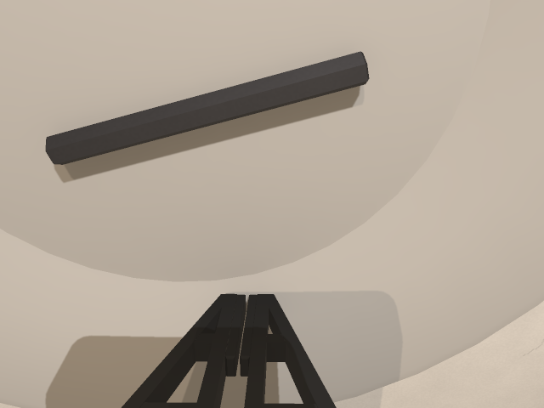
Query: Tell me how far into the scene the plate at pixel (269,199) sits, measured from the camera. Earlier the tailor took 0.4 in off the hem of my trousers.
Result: Roughly 4.3 in.
